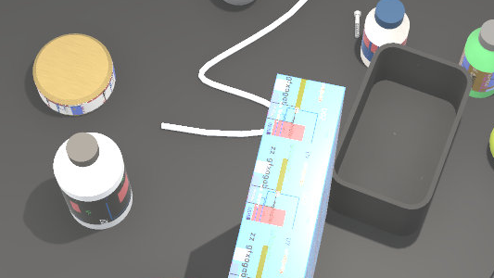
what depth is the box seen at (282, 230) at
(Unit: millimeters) 896 mm.
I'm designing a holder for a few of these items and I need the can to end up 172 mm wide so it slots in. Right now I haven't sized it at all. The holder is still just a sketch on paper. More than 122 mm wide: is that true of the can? Nope.
